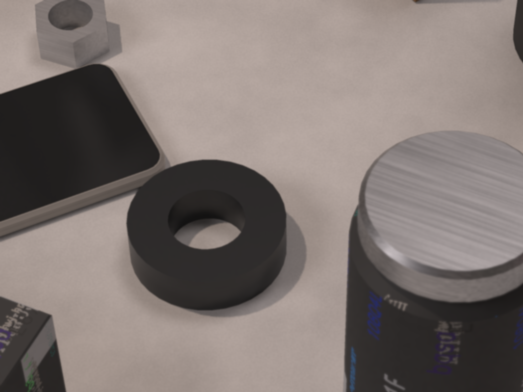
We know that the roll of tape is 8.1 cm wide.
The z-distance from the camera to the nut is 95.1 cm.
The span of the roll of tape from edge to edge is 8.1 cm.
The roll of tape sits 84.2 cm from the camera.
